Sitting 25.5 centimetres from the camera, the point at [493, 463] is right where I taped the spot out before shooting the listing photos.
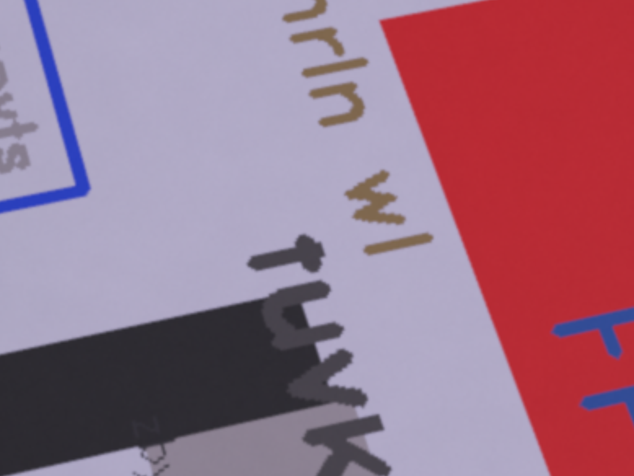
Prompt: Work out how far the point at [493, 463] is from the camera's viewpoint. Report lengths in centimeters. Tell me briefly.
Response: It's 25.5 centimeters away.

